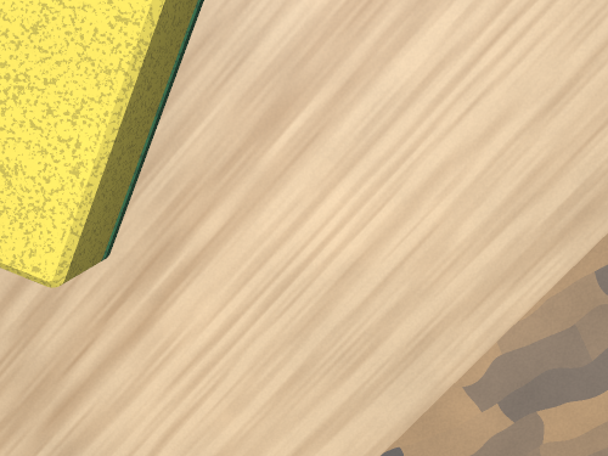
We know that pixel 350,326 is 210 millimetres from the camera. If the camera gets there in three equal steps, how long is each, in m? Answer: 0.07m.
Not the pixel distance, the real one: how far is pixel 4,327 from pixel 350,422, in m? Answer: 0.137m.
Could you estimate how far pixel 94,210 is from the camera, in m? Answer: 0.161m.
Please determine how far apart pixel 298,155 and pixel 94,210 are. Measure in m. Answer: 0.074m.
